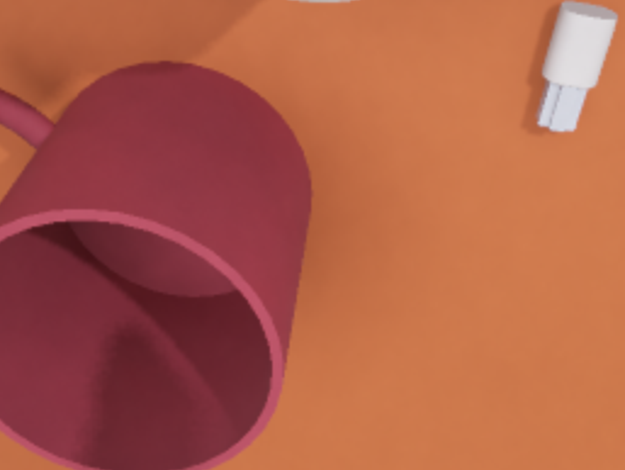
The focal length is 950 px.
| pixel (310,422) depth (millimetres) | 390 |
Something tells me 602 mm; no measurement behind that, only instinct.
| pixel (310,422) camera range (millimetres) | 390 |
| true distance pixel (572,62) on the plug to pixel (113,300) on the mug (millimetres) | 175 |
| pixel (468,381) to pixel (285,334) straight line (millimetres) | 137 |
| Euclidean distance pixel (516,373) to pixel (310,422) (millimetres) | 88 |
